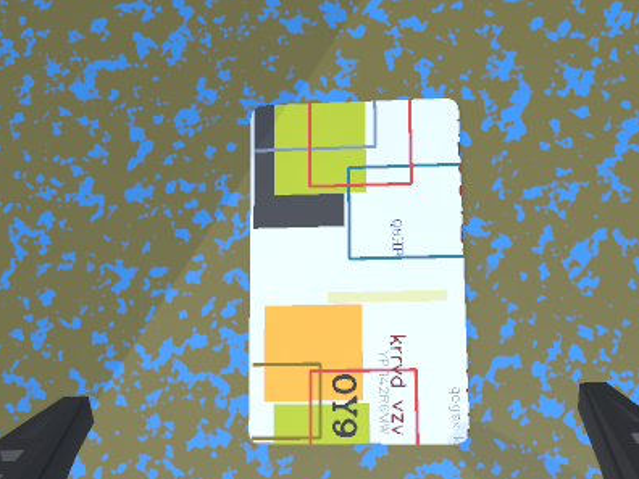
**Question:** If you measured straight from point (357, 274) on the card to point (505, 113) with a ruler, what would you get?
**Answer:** approx. 2.2 inches

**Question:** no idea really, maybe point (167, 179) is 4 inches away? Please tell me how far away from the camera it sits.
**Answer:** approx. 7.9 inches

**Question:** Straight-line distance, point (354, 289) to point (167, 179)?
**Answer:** approx. 2.3 inches

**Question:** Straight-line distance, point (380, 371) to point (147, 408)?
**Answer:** approx. 2.3 inches

